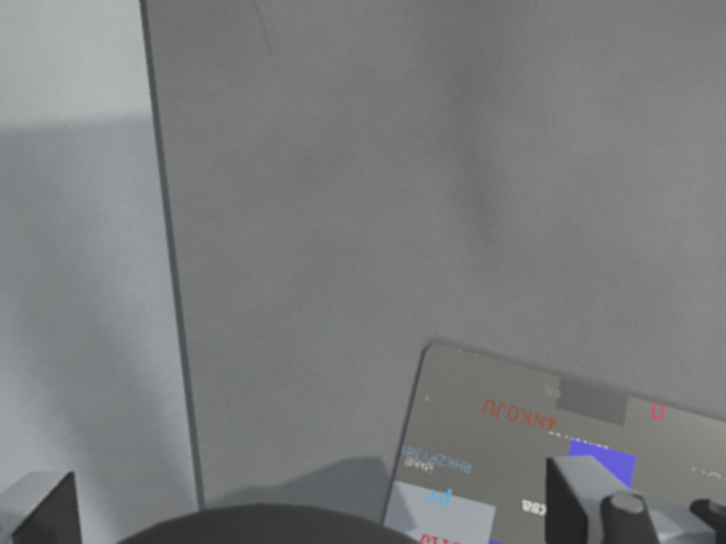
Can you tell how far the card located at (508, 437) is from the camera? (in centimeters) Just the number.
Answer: 15.6
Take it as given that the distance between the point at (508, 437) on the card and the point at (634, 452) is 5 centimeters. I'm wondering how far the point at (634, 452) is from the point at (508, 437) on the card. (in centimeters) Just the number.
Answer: 5
